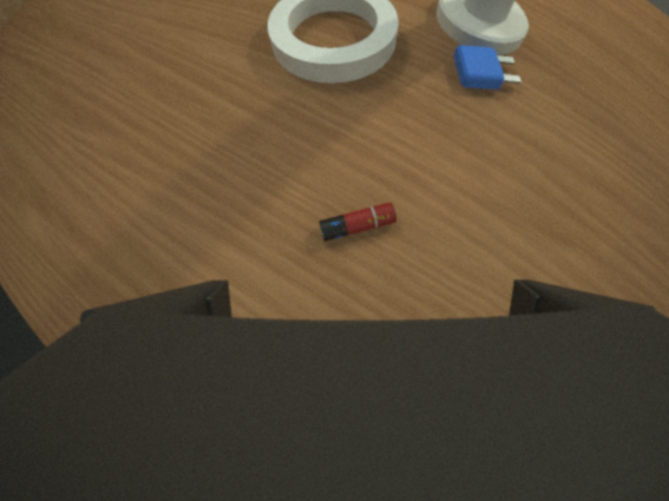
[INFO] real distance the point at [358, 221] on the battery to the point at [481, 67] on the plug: 167mm
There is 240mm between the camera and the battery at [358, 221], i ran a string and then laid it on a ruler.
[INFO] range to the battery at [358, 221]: 240mm
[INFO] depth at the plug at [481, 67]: 261mm
